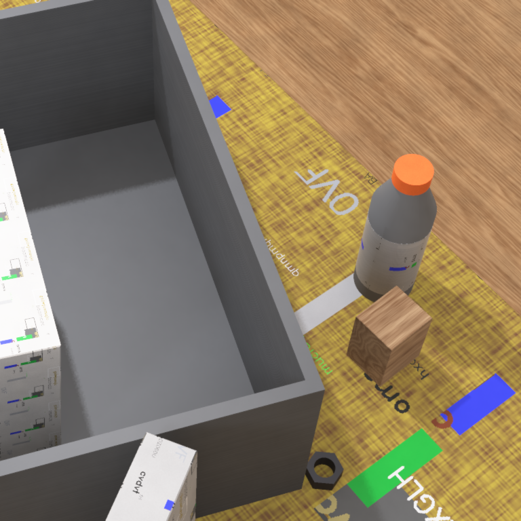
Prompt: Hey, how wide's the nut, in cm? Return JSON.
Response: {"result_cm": 2.7}

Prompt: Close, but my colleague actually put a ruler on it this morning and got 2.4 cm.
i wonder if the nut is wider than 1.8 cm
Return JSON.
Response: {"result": true}

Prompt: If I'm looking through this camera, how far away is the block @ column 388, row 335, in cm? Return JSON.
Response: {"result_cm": 78.8}

